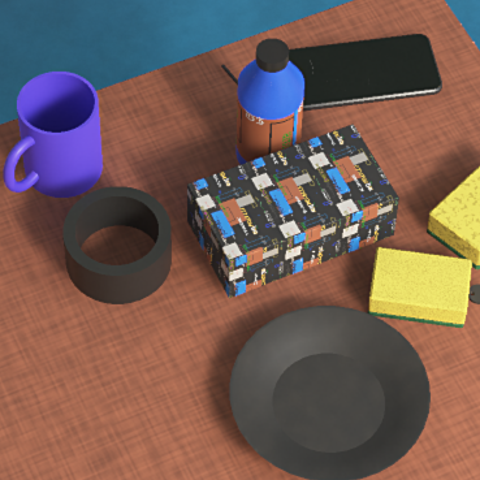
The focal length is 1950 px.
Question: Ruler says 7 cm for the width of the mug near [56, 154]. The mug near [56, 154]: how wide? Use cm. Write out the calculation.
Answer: Physical size ≈ 7.0 cm, as given
Answer: 7.0 cm
